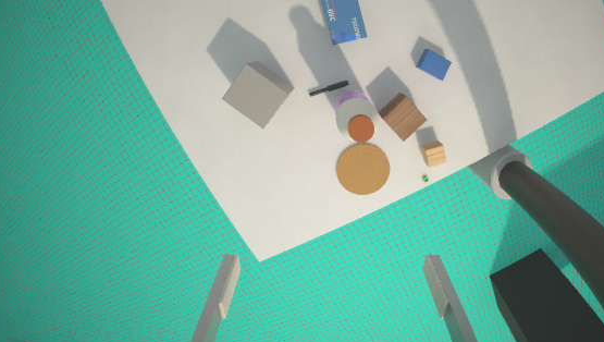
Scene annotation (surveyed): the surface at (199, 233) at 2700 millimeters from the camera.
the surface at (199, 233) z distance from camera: 2700 millimeters
